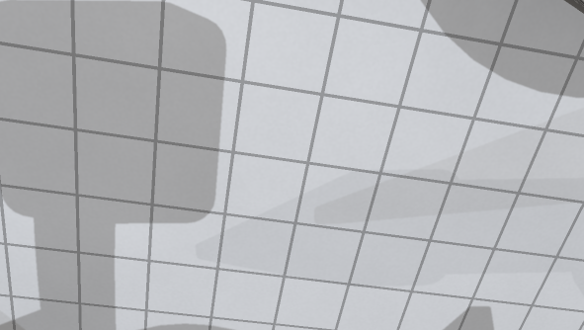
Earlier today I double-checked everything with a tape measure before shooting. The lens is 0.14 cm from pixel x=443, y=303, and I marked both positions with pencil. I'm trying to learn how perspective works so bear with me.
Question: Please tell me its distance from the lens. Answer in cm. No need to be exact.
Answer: That 0.14 cm doesn't fit this picture. I'd estimate 14 cm.

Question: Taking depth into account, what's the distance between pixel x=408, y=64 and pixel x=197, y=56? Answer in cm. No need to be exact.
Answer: Straight line: 4 cm.

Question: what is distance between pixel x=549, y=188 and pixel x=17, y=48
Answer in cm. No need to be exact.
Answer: Straight line: 11 cm.

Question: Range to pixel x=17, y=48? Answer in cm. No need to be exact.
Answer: I'd estimate 11 cm.

